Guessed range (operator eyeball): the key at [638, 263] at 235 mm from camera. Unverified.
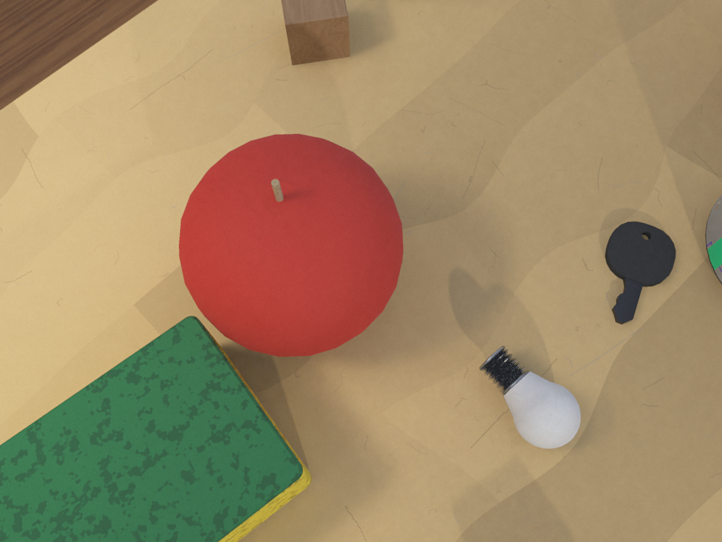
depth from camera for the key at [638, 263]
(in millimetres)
It's about 283 mm away.
